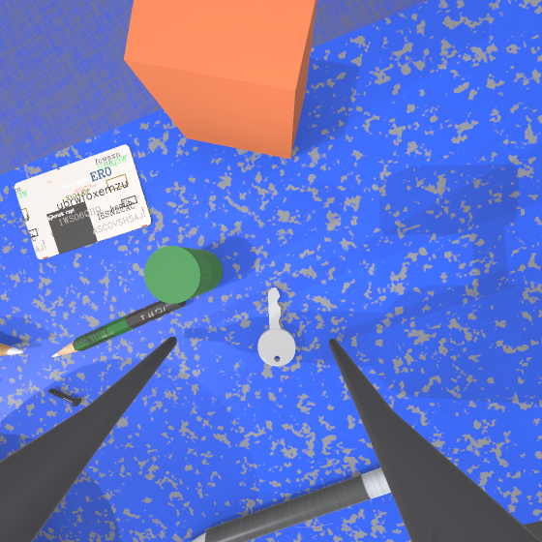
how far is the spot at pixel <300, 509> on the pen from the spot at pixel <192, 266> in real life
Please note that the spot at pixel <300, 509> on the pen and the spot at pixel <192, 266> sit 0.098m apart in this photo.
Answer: 0.098m
